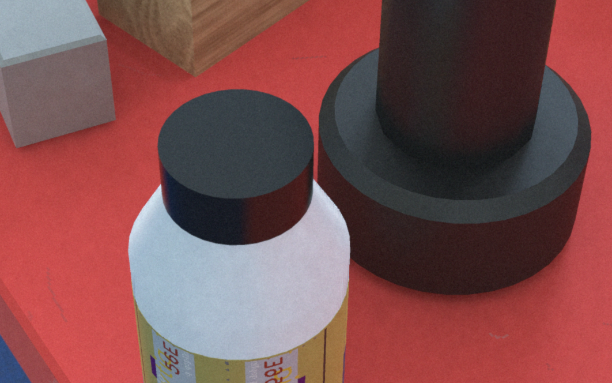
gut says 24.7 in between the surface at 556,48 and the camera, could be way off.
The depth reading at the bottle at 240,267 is 10.9 in.
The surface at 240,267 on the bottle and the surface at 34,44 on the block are 5.5 in apart.
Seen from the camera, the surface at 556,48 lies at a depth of 17.4 in.
